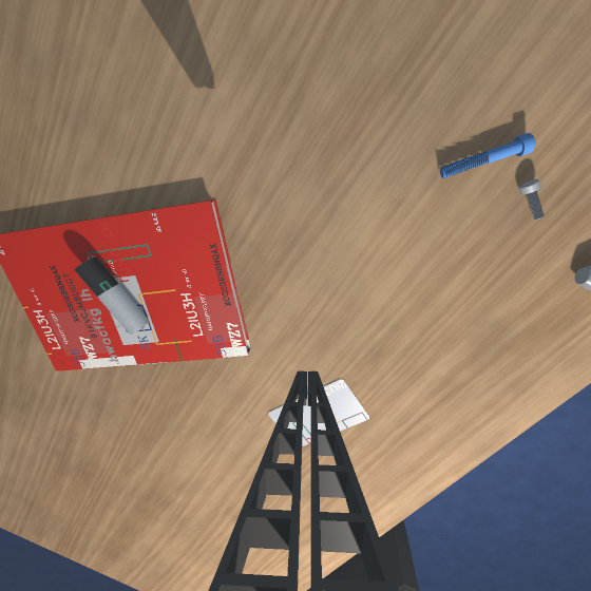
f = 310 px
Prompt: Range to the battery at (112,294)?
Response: approximately 24 centimetres

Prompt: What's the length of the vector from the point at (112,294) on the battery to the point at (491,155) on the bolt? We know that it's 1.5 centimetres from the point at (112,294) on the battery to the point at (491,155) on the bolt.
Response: That 1.5 centimetres doesn't fit this picture. I'd estimate 28.7 centimetres.

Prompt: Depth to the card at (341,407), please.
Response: approximately 29.4 centimetres

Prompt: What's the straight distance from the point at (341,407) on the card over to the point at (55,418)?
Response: approximately 31.4 centimetres

